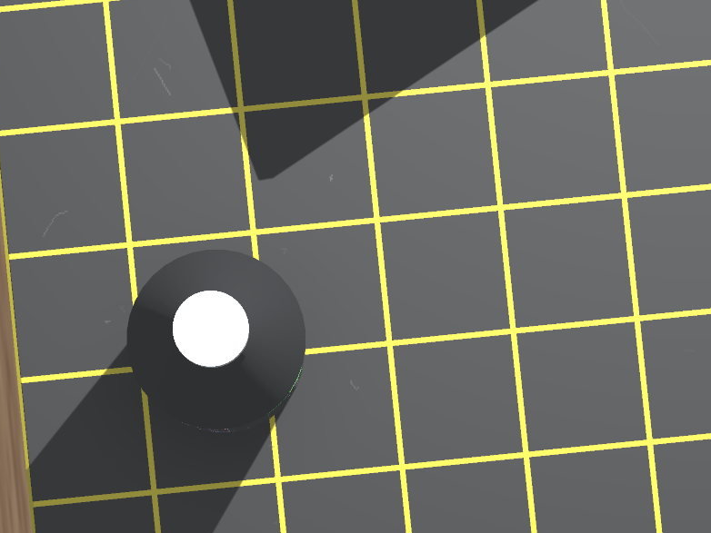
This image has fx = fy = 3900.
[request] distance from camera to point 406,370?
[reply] 1.84 m
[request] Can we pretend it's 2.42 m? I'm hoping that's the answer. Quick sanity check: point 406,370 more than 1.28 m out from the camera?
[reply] yep
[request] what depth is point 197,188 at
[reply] 1.84 m
